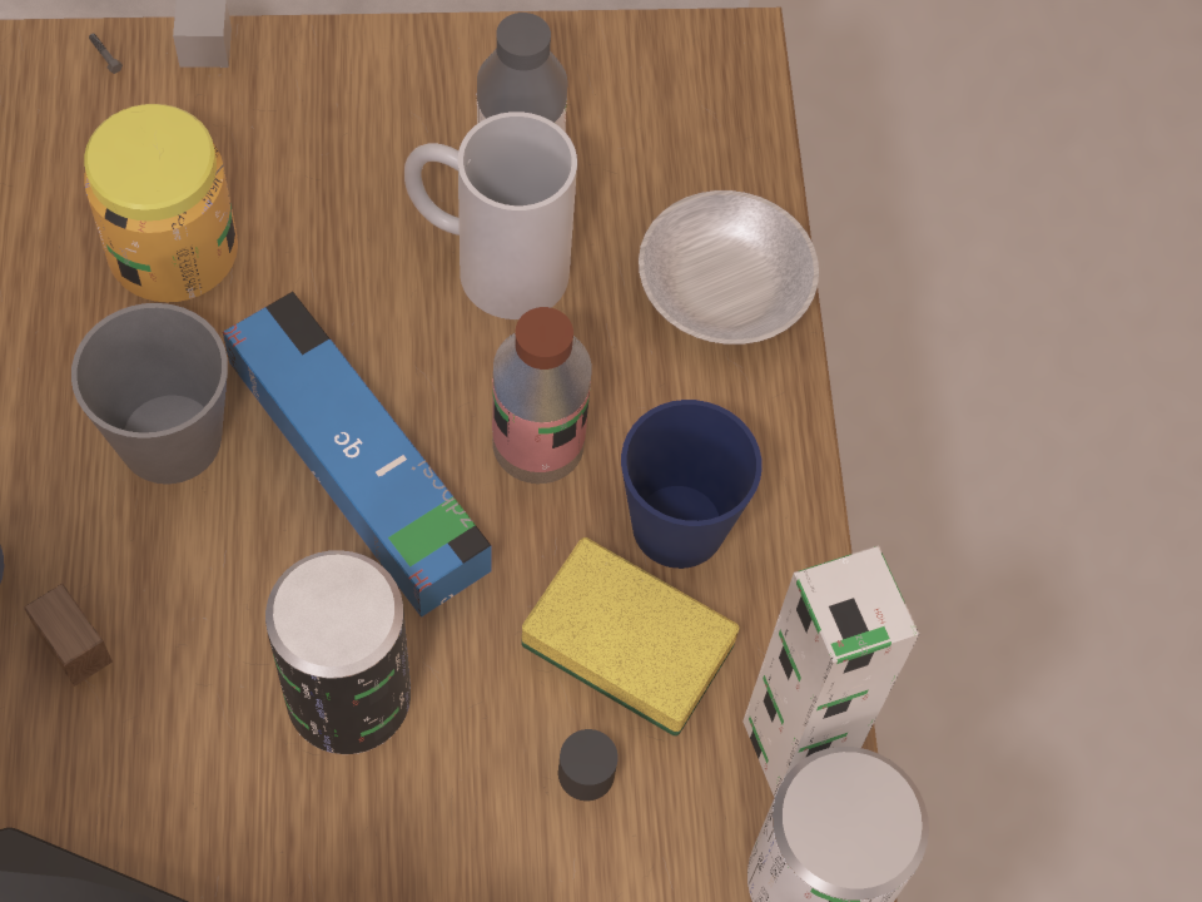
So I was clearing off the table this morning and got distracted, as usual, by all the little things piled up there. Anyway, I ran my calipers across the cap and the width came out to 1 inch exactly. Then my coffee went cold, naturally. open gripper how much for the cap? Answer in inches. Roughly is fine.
1 inch

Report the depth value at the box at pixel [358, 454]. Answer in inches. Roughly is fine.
37 inches

